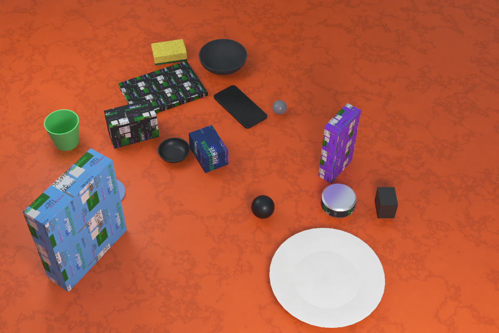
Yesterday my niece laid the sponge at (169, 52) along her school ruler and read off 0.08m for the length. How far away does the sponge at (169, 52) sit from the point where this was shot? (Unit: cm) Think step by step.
Actual size ≈ 8.0 cm (as stated)
Endpoints: (153, 54), (185, 49)
Size in the image = sqrt((185 - 153)^2 + (54 - 49)^2) = 32 px
Focal length ≈ 730 px
Distance = focal length * actual size / size in the image = 730 * 8.0 / 32 = 182.5 cm
